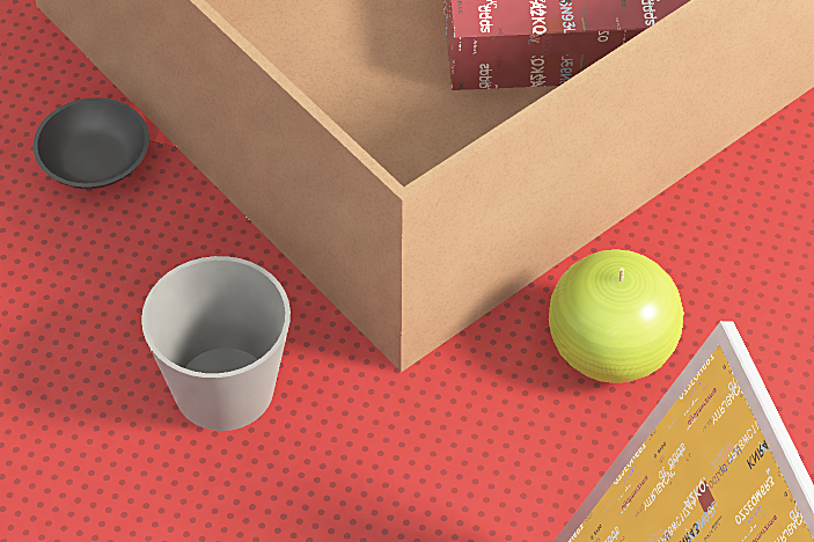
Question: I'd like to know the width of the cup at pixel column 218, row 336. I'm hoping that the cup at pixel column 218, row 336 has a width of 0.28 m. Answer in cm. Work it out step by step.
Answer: Depth ≈ 125.6 cm
Opposite edges: (161, 370), (289, 309)
Size in the image = sqrt((289 - 161)^2 + (370 - 309)^2) = 142 px
Focal length ≈ 2170 px
Actual size = depth * size in the image / focal length = 125.6 * 142 / 2170 = 8.2 cm
